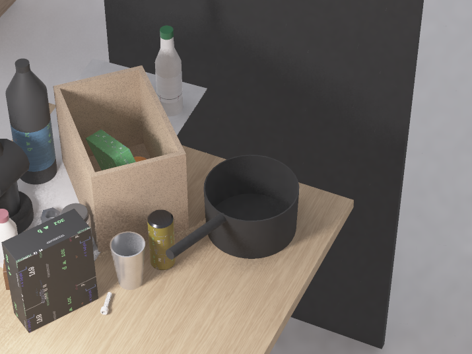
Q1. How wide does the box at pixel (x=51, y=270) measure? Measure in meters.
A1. The box at pixel (x=51, y=270): about 0.18 m.

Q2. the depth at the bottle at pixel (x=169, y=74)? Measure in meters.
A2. 3.13 m, roughly.

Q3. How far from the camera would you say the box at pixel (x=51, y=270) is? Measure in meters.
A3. About 2.69 m.

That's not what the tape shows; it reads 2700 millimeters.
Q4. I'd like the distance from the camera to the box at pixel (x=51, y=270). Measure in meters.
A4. Depth: 2.7 m.

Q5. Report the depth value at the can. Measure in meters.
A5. The camera is 2.82 m from the can.

